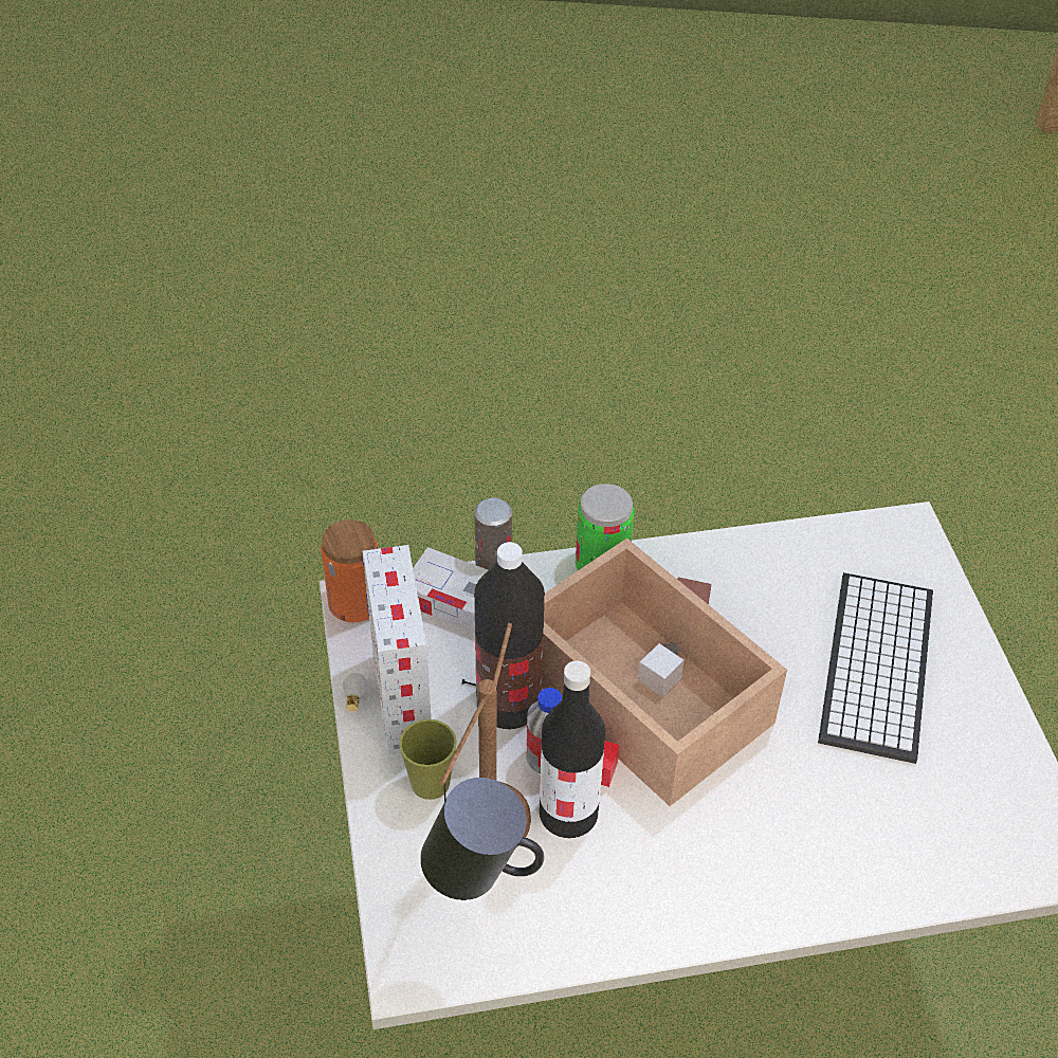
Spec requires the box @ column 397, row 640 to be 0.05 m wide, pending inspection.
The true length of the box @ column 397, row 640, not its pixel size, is 0.23 m.
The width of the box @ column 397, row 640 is 0.06 m.
